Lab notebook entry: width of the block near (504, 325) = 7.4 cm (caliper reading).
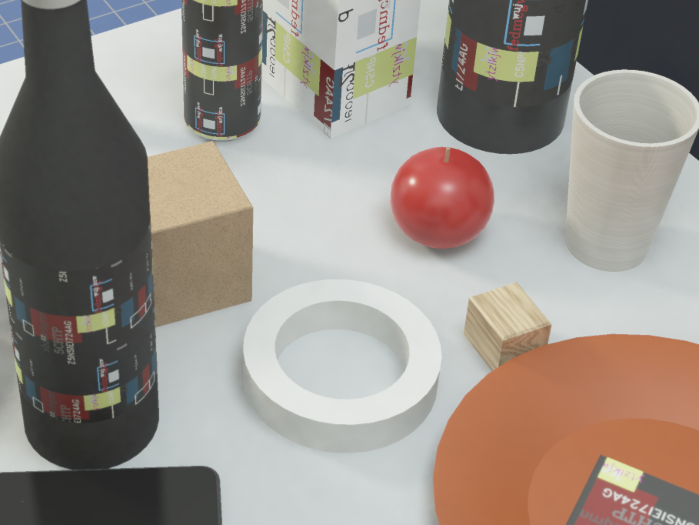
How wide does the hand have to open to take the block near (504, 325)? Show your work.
Actual size = 7.4 cm (from the question)
Answer: 7.4 cm
